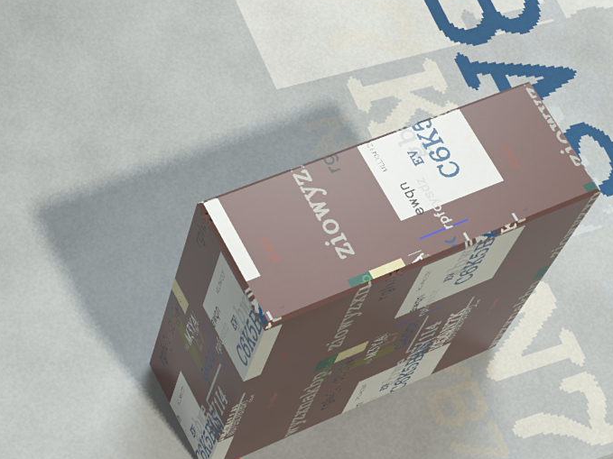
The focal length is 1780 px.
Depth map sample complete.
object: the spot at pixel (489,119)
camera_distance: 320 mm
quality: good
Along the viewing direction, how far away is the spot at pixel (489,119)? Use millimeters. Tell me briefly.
Based on your figure, 320 mm.
